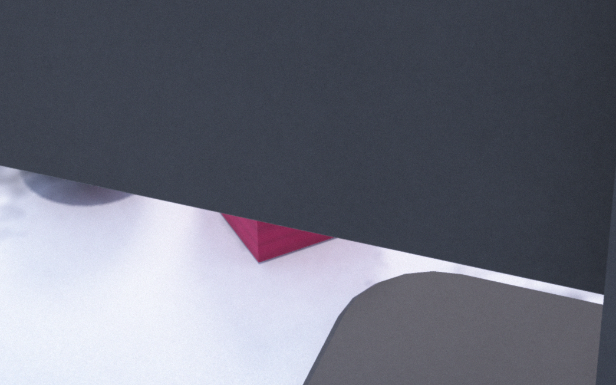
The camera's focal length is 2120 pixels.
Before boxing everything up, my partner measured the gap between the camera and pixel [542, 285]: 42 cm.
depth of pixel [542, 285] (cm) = 42
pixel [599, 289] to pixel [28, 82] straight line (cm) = 9
